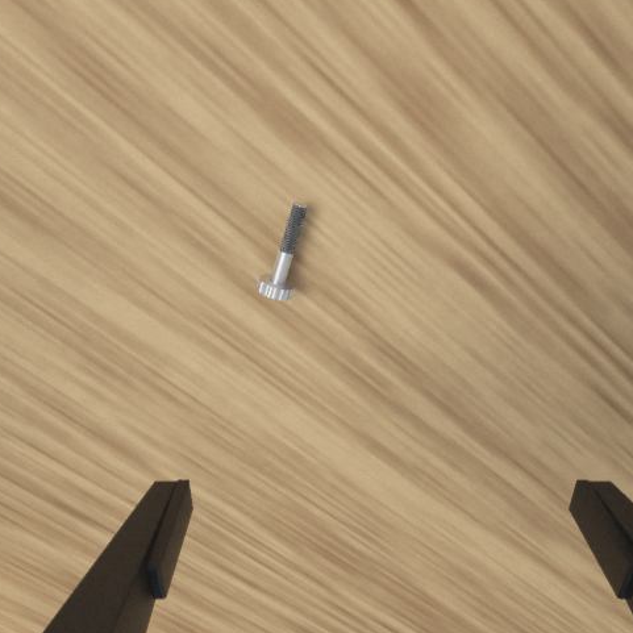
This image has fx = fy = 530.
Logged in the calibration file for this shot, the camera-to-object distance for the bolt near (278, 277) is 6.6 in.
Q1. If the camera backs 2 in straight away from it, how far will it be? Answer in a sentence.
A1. That would be 8.6 in.

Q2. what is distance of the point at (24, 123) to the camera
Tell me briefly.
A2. 6.3 in from the camera.

